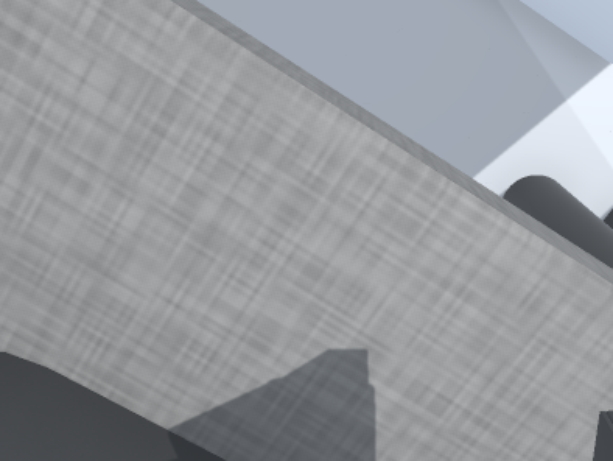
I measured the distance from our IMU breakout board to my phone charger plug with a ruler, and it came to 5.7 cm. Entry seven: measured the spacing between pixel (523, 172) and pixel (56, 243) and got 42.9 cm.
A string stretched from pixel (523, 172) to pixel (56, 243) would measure 42.9 cm.
